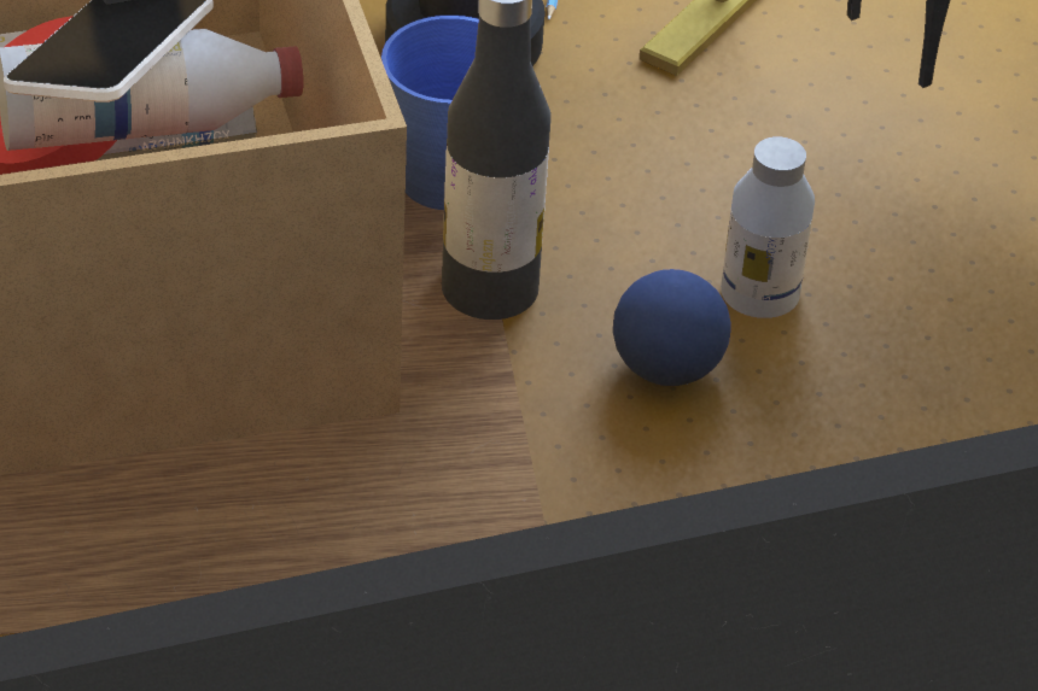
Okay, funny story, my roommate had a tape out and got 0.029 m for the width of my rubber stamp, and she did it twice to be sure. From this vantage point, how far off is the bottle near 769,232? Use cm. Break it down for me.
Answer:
True size ≈ 4.7 cm
Edge pixels: (729, 221), (809, 233)
Size in pixels = √((809 - 729)² + (233 - 221)²) = 81 px
Focal length ≈ 2750 px
Distance from the camera = focal length × true size / size in pixels = 2750 × 4.7 / 81 = 159.6 cm
